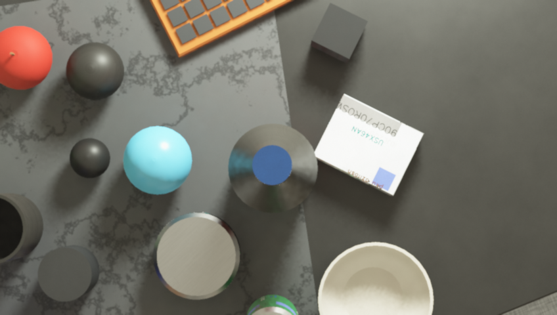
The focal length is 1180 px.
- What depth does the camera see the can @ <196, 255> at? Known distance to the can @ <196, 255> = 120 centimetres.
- 120 centimetres
